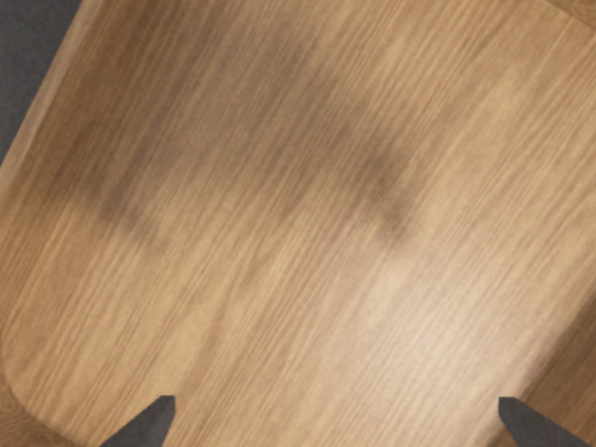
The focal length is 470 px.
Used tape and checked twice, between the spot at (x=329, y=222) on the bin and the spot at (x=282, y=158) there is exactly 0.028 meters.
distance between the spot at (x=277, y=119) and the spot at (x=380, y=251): 0.059 meters
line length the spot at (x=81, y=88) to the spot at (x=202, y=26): 0.047 meters
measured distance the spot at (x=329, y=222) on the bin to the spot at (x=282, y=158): 0.028 meters
